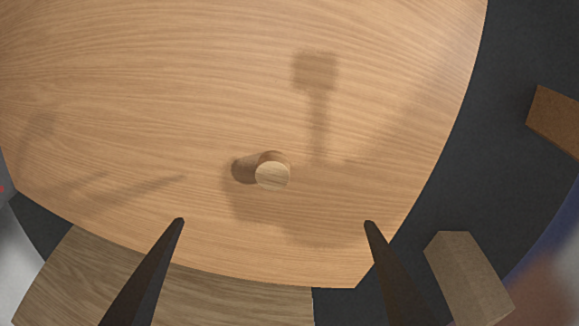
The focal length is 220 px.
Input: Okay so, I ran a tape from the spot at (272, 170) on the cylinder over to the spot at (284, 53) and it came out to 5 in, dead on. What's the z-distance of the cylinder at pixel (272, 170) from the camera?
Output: 10 in
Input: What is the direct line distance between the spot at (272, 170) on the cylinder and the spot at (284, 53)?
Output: 5 in
